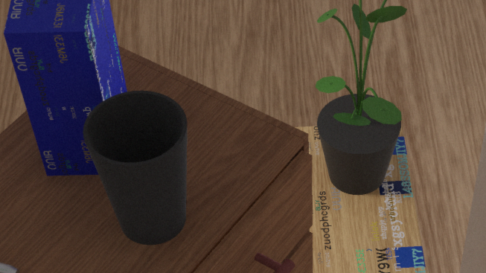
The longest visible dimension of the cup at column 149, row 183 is 13 cm.
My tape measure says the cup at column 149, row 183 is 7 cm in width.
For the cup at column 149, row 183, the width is 7 cm.
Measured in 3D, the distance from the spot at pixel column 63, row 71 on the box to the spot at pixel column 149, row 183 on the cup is 11 cm.
